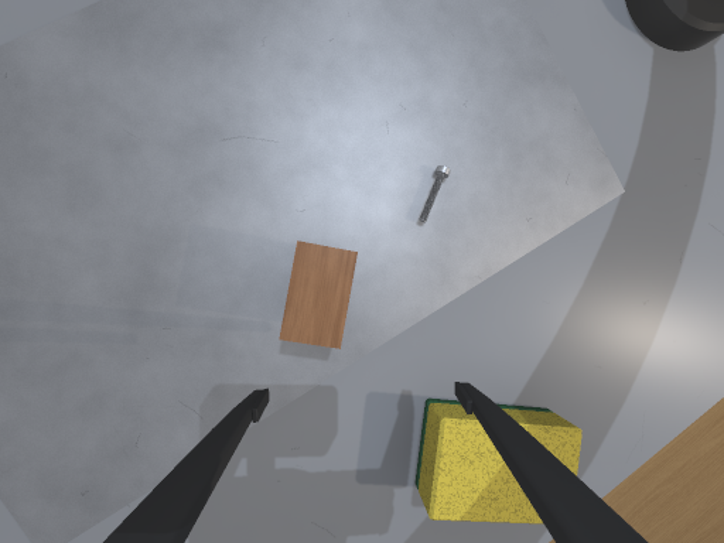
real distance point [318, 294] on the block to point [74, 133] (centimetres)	18
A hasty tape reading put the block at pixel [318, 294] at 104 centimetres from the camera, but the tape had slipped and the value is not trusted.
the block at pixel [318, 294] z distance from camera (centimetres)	15
